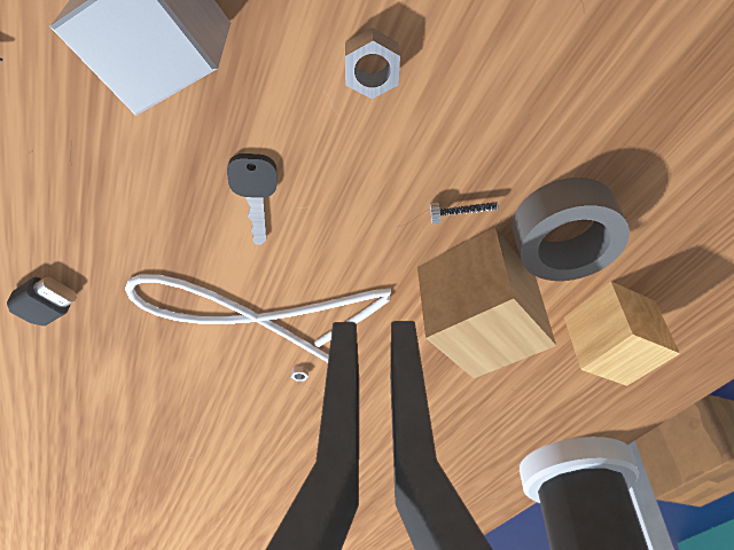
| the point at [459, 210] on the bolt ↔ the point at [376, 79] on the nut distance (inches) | 2.9 |
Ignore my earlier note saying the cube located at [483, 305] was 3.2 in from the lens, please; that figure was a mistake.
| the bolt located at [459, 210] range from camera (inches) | 10.4 |
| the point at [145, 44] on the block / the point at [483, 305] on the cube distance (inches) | 6.5 |
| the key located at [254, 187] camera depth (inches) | 9.9 |
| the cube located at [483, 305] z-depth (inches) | 10.1 |
